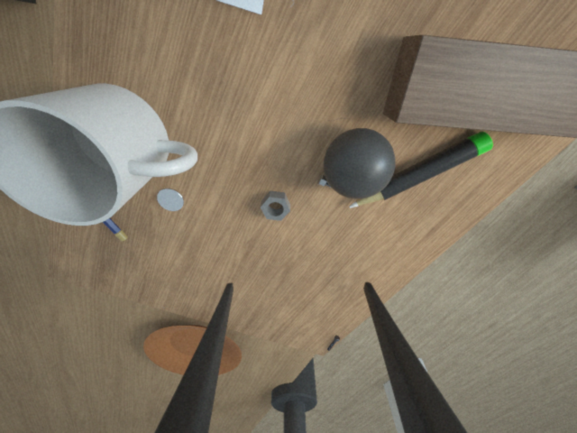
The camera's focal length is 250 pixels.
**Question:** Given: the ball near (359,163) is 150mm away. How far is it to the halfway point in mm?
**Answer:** 75mm

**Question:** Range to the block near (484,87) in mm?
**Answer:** 144mm

